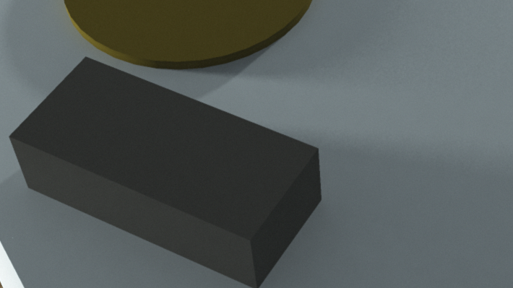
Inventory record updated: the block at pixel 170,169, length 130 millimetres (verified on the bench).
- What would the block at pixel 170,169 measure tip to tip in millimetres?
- 130 millimetres
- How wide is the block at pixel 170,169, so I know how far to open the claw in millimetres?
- 66 millimetres
